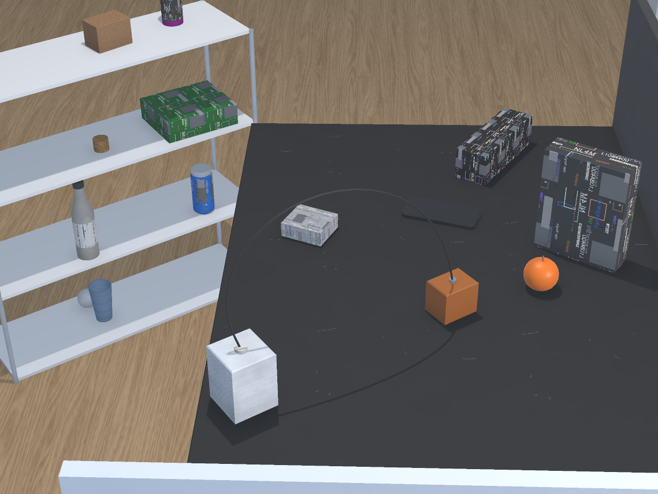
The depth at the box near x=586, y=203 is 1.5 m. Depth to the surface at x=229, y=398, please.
1.276 m.
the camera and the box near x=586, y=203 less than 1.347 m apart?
No.
